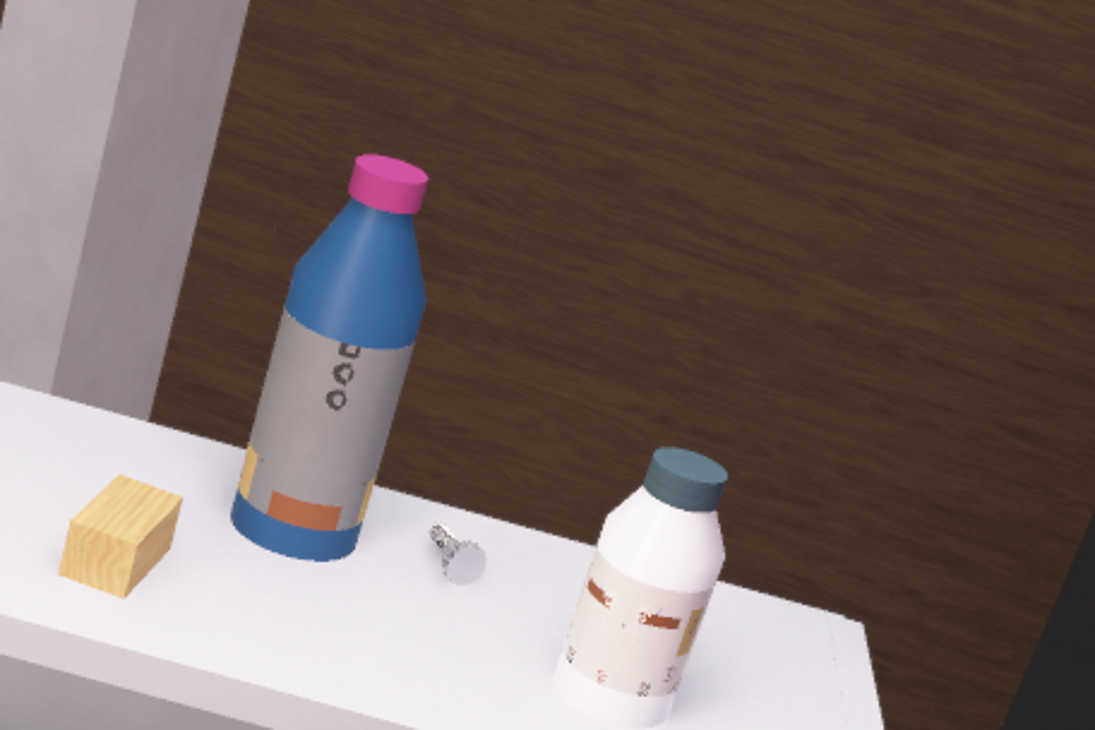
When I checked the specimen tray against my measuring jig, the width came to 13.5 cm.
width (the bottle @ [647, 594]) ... 4.9 cm
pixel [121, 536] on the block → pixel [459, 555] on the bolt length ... 16.2 cm
